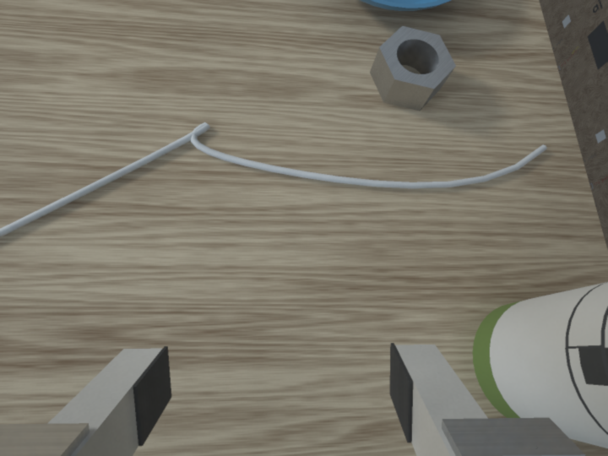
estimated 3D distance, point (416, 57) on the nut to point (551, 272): 143mm.
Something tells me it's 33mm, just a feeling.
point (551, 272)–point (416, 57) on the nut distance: 143mm.
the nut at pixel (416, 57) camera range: 232mm.
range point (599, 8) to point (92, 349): 824mm.
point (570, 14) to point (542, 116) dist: 621mm.
